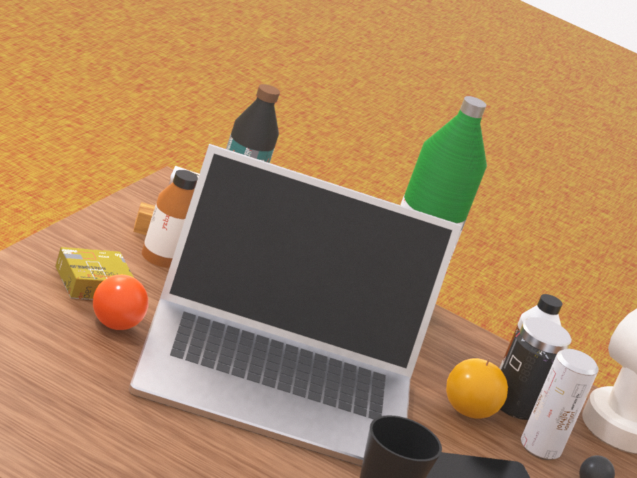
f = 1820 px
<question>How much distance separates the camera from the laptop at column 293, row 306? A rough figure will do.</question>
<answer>That's 227 cm.</answer>
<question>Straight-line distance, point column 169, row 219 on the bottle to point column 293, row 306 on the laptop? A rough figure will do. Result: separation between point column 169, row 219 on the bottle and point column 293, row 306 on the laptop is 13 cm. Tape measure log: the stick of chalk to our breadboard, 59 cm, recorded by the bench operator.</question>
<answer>Straight line: 13 cm.</answer>
